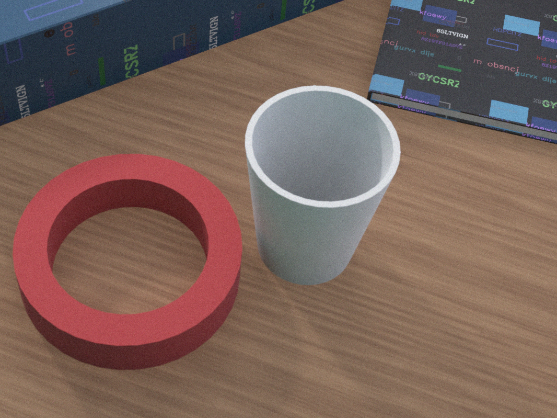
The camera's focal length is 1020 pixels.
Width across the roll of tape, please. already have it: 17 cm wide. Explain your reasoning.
True size ~ 17.0 cm (given)
No estimate is needed, so the answer is 17.0 cm.
